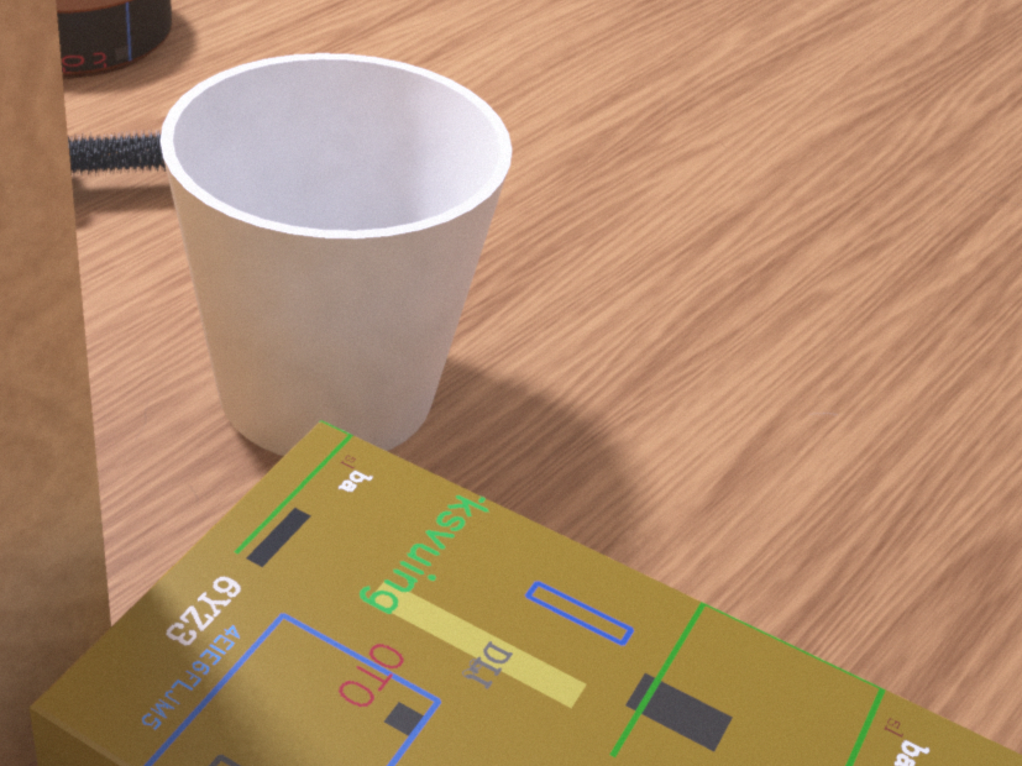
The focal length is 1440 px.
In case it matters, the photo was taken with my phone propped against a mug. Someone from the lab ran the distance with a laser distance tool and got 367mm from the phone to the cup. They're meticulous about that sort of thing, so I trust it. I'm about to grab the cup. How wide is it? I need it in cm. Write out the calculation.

Depth ≈ 36.7 cm (your figure)
Endpoints: (192, 285), (492, 217)
Size in the image = √((492 − 192)² + (285 − 217)²) = 308 px
Real size = depth × size in the image / focal length = 36.7 × 308 / 1440 = 7.8 cm
